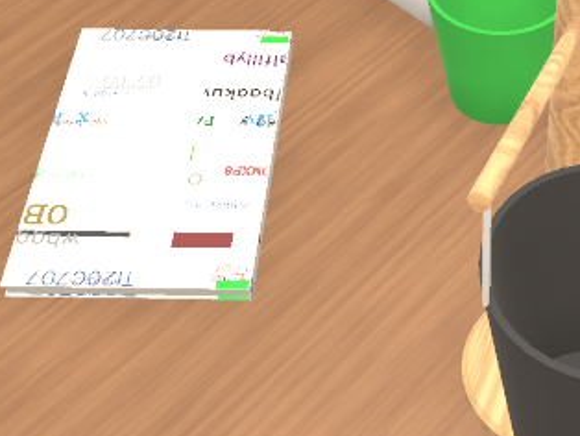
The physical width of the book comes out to 14.5 cm.
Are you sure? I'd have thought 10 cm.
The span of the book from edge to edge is 14.5 cm.
